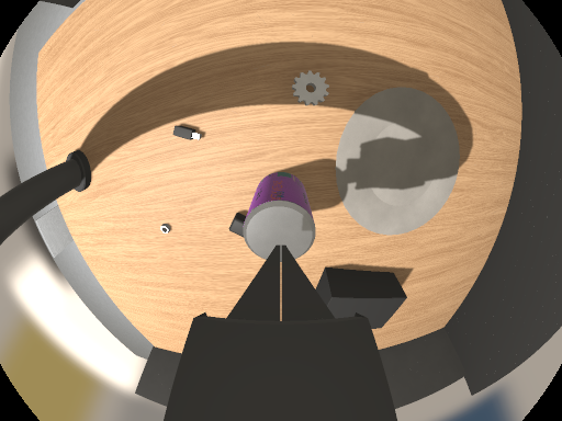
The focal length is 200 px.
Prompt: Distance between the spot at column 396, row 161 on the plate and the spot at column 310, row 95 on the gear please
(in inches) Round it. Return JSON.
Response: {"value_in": 6}

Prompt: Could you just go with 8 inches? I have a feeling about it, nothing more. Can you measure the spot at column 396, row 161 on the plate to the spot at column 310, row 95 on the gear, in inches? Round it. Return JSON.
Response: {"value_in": 6}

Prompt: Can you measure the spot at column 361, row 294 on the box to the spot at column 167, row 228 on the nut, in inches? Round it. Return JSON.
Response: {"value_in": 14}

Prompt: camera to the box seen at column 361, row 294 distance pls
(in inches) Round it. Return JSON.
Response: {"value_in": 12}

